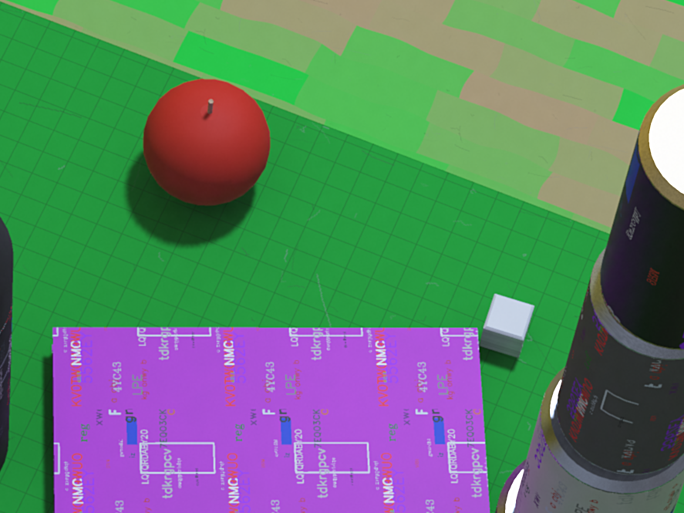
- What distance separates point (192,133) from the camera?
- ~6.7 ft
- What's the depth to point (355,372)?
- ~6.6 ft
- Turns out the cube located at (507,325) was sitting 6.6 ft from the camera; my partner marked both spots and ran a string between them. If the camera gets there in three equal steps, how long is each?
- 2.2 ft
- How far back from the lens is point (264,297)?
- ~6.7 ft
